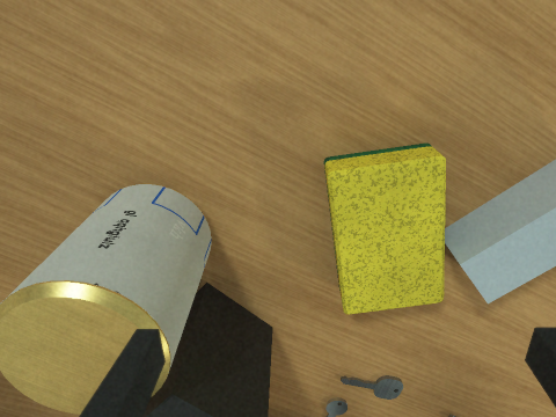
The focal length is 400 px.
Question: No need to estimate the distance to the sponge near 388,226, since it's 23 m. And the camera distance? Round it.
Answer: About 23 centimeters, going by the photo. Is 23 m a typo?

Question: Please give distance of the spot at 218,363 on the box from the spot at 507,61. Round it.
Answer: 24 centimeters

